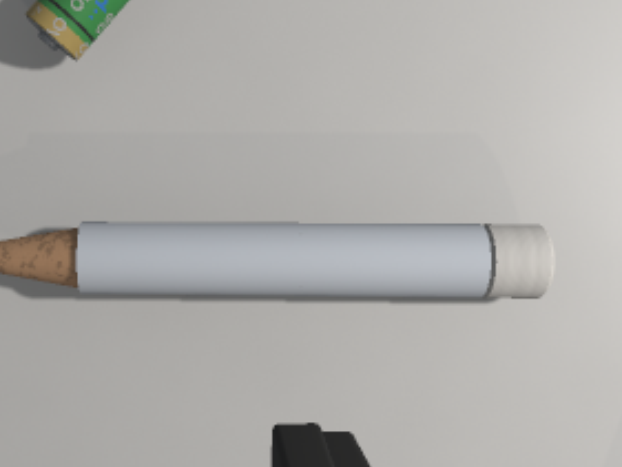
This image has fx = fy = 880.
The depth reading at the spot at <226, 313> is 7.4 inches.
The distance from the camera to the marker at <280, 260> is 6.9 inches.
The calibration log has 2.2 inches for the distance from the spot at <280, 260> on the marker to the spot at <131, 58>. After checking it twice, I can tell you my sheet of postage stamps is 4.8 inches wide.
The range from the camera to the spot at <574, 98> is 7.9 inches.
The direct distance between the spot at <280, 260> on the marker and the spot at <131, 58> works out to 2.2 inches.
